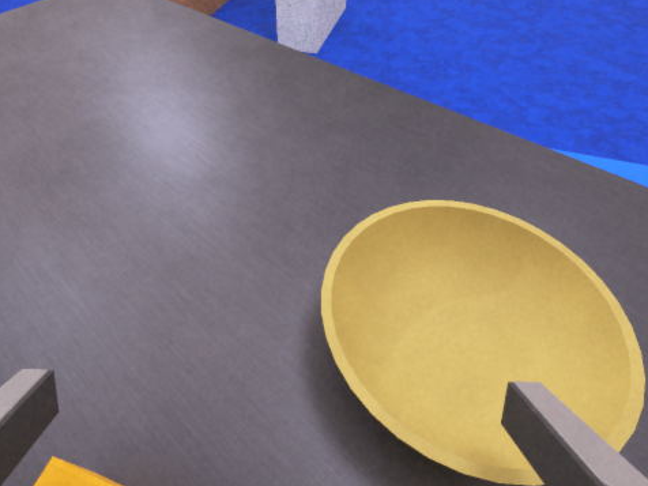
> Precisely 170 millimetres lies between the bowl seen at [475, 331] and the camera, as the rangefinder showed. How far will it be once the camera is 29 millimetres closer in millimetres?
That comes to 141 millimetres.
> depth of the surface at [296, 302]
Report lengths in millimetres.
178 millimetres.
